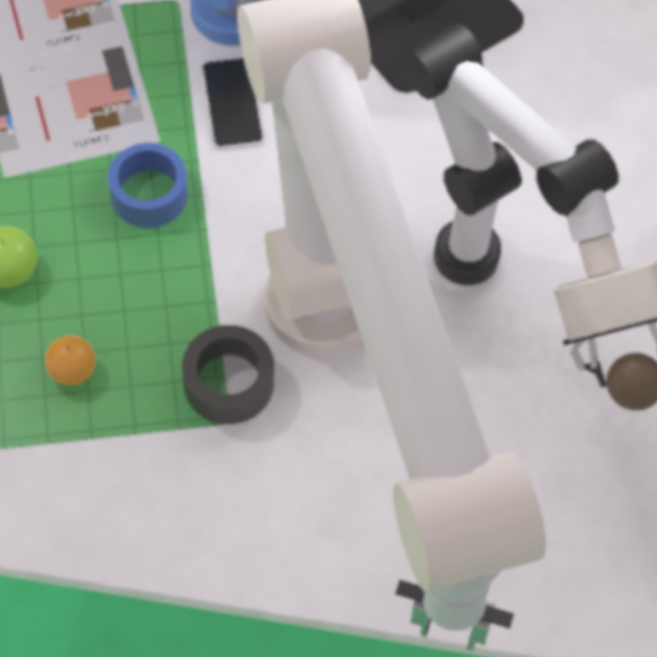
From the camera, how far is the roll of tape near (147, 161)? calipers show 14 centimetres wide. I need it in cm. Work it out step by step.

Actual size = 14.0 cm (your figure)
Endpoints: (109, 186), (186, 186)
Apparent size = 186 − 109 = 77 px
Focal length ≈ 1830 px
Depth = focal length × actual size ÷ apparent size = 1830 × 14.0 ÷ 77 = 332.7 cm
